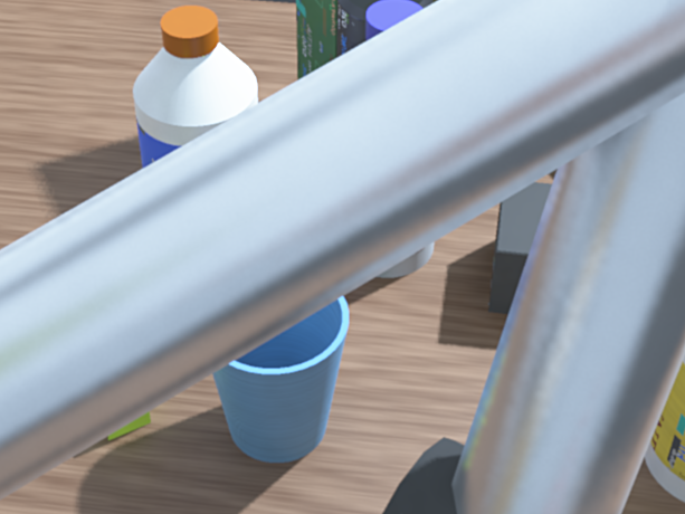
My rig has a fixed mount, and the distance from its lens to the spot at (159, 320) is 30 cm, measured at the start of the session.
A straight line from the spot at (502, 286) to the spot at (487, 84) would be 31.3 cm long.
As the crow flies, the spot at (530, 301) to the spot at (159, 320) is 12.5 cm.
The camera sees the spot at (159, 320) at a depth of 30 cm.
